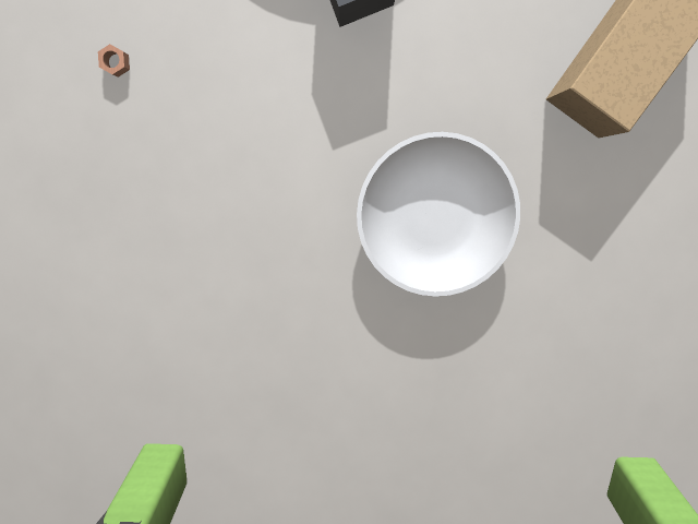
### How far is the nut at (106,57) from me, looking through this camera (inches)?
12.6

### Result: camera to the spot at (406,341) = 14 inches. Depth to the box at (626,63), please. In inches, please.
11.5

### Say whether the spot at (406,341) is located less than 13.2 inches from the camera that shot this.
no

